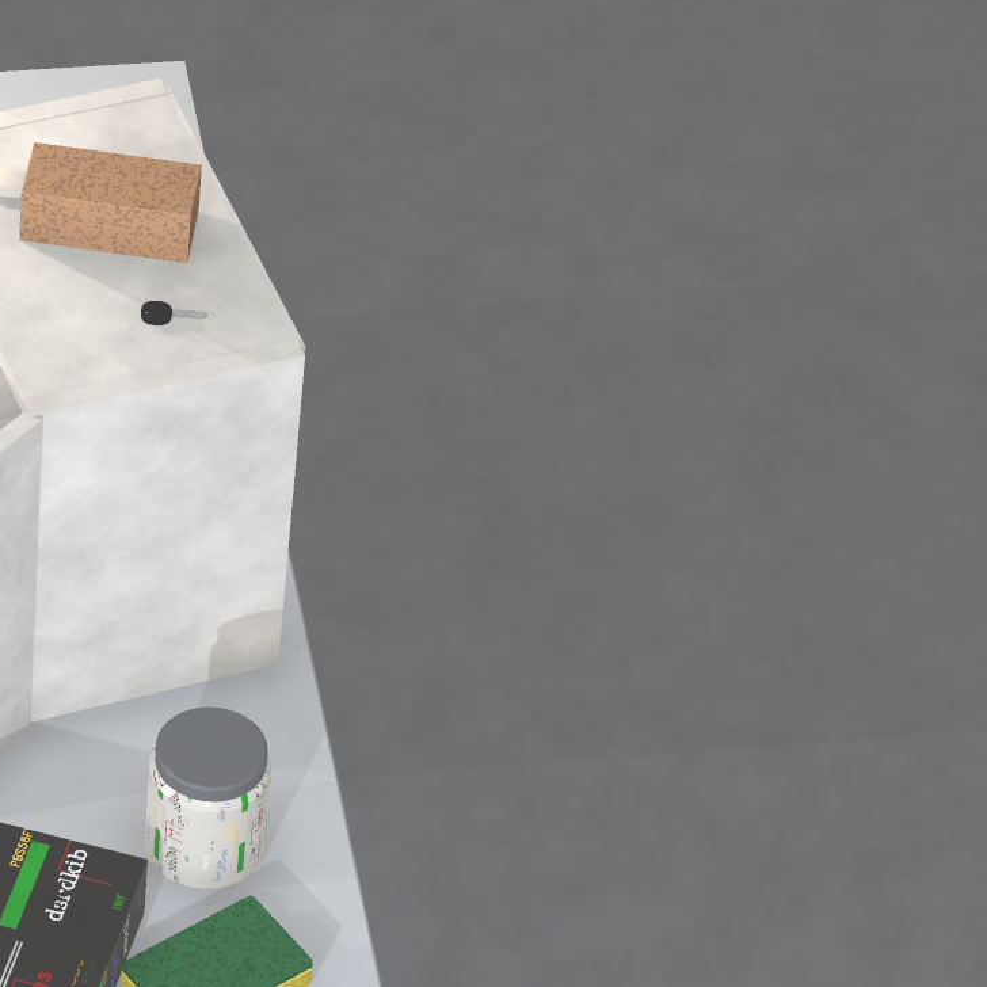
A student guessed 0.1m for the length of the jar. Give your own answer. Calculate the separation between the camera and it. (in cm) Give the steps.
Physical span: about 12.8 cm
Endpoints: (202, 887), (214, 708)
Apparent span = sqrt((214 - 202)^2 + (887 - 708)^2) = 179 px
Focal length: about 5900 px
Distance from the camera = focal length * physical span / apparent span = 5900 * 12.8 / 179 = 421.9 cm
